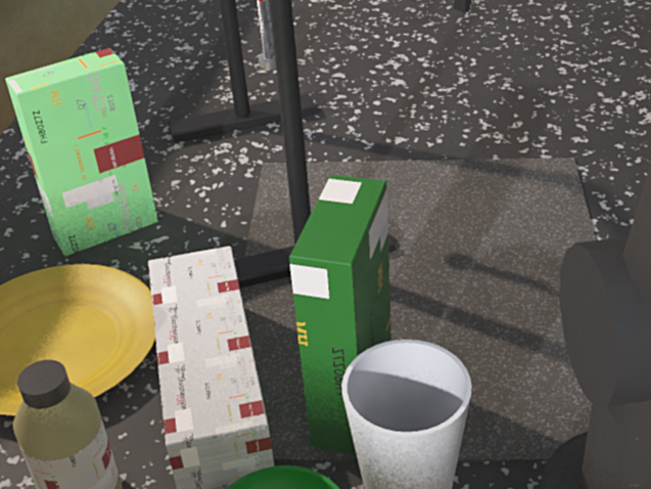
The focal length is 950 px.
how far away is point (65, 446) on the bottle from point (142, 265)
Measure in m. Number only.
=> 0.286
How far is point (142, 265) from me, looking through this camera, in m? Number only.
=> 0.874
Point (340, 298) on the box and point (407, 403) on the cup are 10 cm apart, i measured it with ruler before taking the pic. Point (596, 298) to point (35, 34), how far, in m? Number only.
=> 1.052
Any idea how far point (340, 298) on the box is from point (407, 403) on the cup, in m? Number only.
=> 0.1
